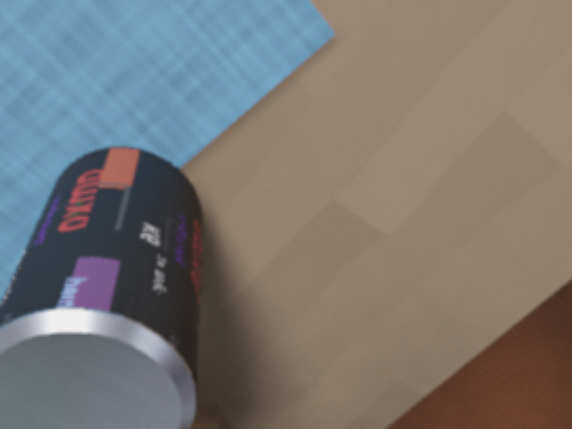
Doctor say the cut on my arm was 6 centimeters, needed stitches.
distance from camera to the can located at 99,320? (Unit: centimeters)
17.6

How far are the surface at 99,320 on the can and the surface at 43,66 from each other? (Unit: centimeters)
12.9

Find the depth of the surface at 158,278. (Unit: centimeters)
20.5

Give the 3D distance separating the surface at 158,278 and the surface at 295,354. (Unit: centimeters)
15.5

